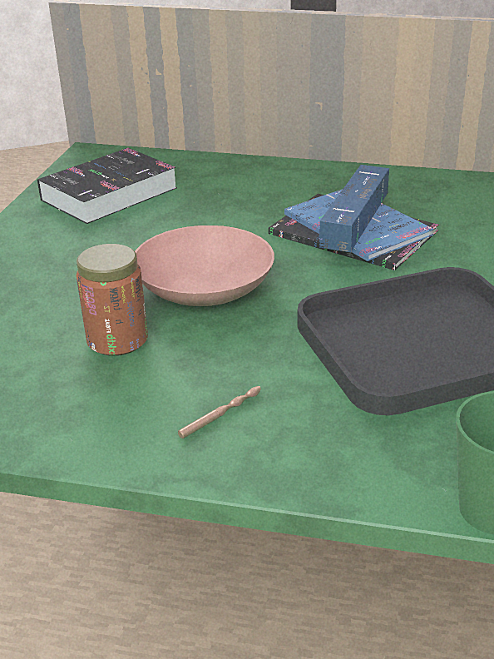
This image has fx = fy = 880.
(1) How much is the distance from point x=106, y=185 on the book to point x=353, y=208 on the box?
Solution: roughly 388 mm
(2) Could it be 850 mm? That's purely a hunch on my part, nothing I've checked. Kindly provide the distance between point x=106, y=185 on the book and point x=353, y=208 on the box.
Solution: roughly 388 mm
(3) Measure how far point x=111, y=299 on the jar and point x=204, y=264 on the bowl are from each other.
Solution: roughly 239 mm
